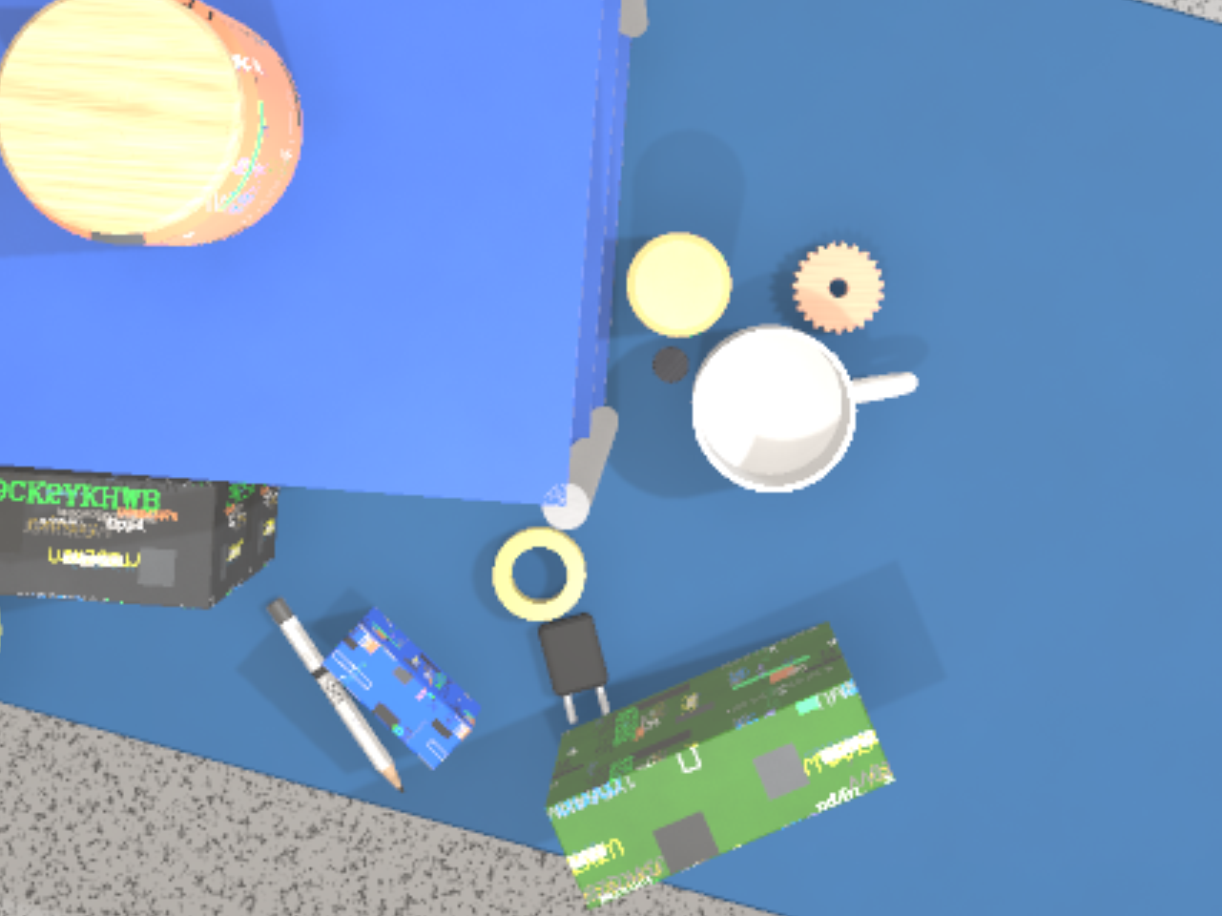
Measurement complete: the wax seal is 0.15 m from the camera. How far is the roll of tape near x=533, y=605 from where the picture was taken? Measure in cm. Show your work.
True span ≈ 5.1 cm
Edge pixels: (506, 606), (571, 542)
Span in the image = √((571 − 506)² + (606 − 542)²) = 91 px
Focal length ≈ 2790 px
Distance = focal length × true span / span in the image = 2790 × 5.1 / 91 = 156.4 cm
